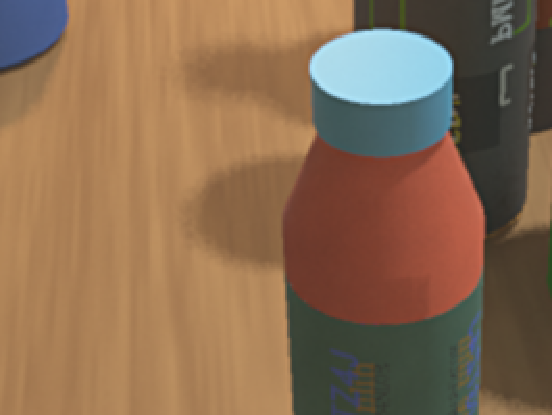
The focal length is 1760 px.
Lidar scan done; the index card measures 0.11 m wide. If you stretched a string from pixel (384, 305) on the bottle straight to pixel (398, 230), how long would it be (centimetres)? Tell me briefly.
Just about 1.8 centimeters.
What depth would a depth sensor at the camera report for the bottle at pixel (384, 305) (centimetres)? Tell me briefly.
Around 38.2 centimeters.
